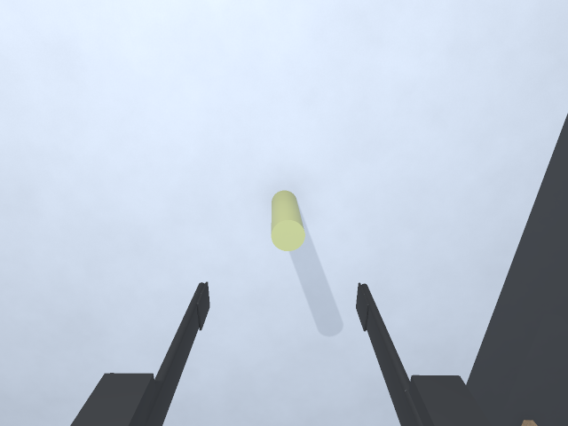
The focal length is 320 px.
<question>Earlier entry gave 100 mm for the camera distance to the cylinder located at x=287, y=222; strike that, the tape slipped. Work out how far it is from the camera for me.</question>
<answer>That's 201 mm.</answer>
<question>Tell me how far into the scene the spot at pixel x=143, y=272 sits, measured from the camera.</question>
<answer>290 mm.</answer>
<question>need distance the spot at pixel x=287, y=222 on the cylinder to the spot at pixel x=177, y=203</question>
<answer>Around 116 mm.</answer>
